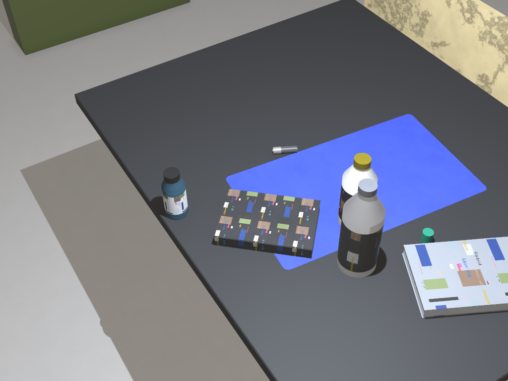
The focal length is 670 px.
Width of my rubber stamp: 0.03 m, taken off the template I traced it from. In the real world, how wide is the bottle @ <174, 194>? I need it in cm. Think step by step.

Depth ≈ 122.6 cm
Edge pixels: (162, 195), (185, 192)
Size in the image = √((185 − 162)² + (195 − 192)²) = 23 px
True size = depth × size in the image ÷ focal length = 122.6 × 23 ÷ 670 = 4.2 cm
